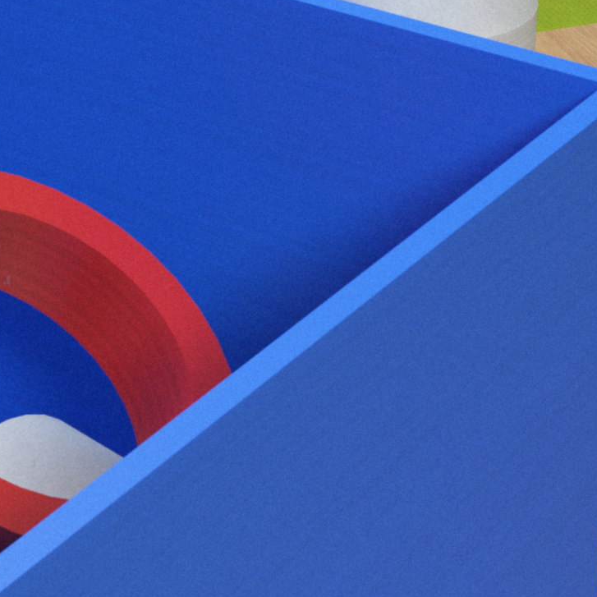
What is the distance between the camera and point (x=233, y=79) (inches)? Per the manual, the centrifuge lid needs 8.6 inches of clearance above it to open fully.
roughly 21.2 inches
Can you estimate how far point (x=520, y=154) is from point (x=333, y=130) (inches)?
roughly 3.3 inches
